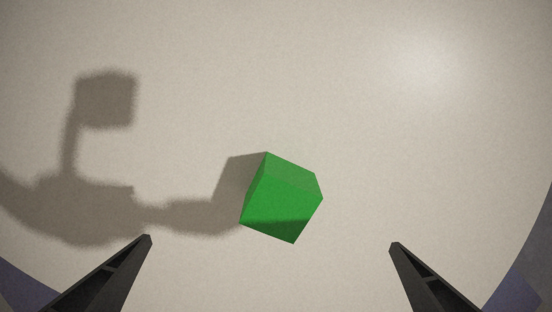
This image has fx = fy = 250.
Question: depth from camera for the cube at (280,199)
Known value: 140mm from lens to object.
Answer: The camera is 140mm from the cube at (280,199).

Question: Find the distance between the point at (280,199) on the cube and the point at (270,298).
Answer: I get 145mm.

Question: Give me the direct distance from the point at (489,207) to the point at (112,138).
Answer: I get 366mm.

